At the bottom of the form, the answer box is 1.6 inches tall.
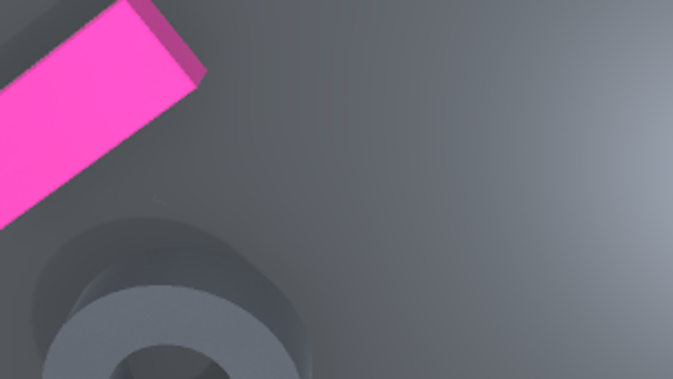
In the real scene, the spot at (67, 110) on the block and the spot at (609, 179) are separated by 5 inches, point to point.
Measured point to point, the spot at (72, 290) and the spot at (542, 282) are 5 inches apart.
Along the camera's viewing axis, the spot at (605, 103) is 9 inches out.
